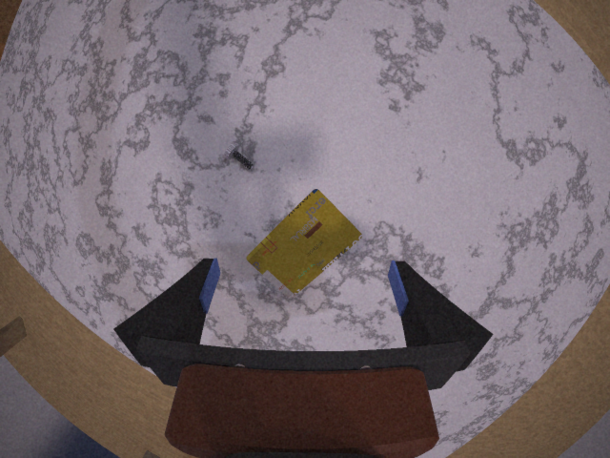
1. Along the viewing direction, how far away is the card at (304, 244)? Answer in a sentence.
Measured from the camera, the card at (304, 244) is 226 mm away.
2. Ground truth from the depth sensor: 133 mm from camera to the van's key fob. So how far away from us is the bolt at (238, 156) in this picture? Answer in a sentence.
The distance from the camera to the bolt at (238, 156) is 201 mm.
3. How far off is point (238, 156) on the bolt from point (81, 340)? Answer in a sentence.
The distance from point (238, 156) on the bolt to point (81, 340) is 2330 mm.
